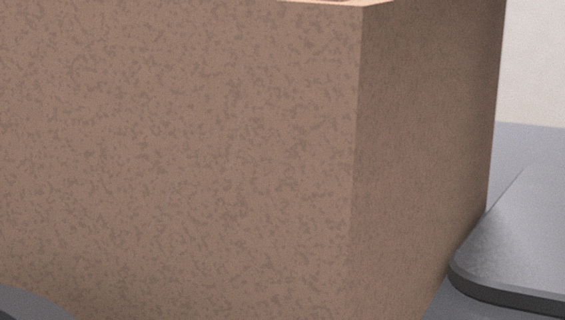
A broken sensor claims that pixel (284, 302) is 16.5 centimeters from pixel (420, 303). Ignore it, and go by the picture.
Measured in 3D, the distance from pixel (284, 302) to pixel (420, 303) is 10.7 centimeters.
